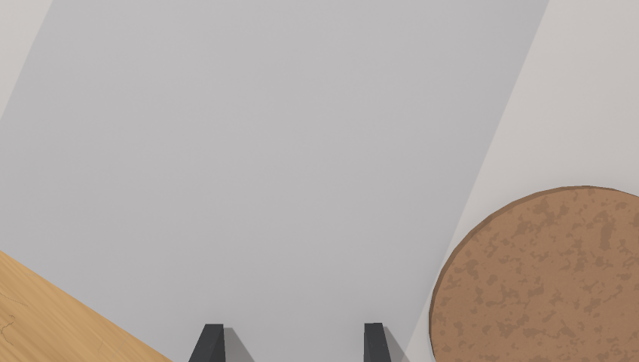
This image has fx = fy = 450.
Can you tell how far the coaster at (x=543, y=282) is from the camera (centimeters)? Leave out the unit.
15
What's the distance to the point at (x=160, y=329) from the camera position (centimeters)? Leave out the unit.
16
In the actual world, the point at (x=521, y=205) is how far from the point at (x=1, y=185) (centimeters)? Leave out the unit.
16.8
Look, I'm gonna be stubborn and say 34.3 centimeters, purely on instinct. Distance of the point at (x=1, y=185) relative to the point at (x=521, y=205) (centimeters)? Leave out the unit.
16.8
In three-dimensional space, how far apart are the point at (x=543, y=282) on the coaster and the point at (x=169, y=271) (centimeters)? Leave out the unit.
12.5
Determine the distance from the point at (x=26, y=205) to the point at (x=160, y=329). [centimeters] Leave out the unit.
6.1
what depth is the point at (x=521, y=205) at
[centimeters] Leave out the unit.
14.4
